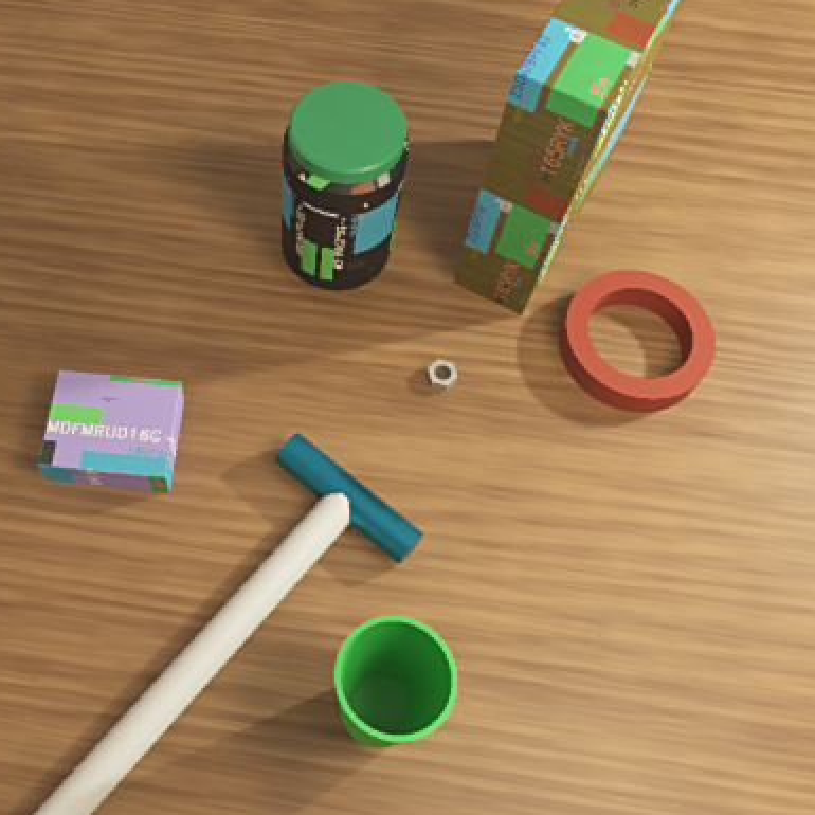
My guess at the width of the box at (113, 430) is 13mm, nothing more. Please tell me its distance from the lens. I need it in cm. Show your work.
True size ≈ 9.1 cm
Opposite edges: (46, 424), (177, 437)
Size in pixels = √((177 - 46)² + (437 - 424)²) = 132 px
Focal length ≈ 1020 px
Depth = focal length × true size / size in pixels = 1020 × 9.1 / 132 = 70.3 cm
